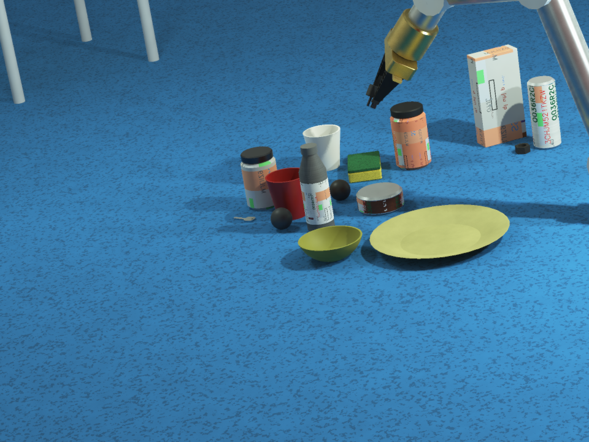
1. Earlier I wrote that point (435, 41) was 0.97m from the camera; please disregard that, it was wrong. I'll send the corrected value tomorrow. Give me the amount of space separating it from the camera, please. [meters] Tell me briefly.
Point (435, 41) sits about 4.21m away.
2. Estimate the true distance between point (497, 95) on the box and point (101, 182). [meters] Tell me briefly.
About 0.83m, straight-line.
